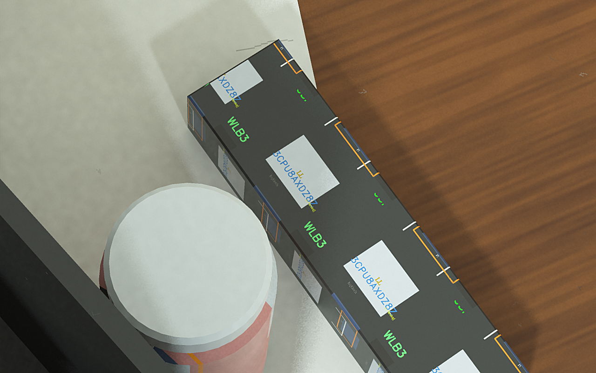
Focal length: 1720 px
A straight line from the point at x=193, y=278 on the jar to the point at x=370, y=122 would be 180 mm long.
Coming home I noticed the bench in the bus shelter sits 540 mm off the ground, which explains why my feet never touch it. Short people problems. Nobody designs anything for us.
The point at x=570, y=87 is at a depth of 728 mm.
